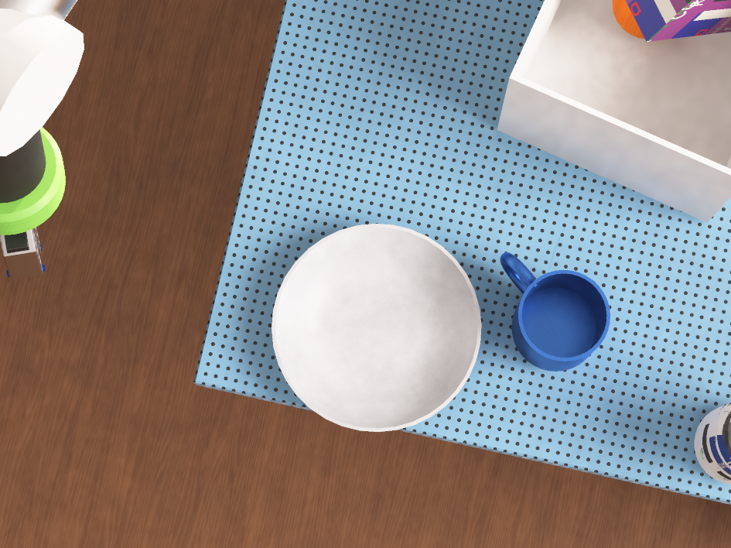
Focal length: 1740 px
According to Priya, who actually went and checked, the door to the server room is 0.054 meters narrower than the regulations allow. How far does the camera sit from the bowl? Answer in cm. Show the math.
True size ~ 17.6 cm
Opposite edges: (283, 374), (469, 281)
Size in pixels = sqrt((469 - 283)**2 + (374 - 281)**2) = 208 px
Distance from the camera = focal length * true size / size in pixels = 1740 * 17.6 / 208 = 147.2 cm
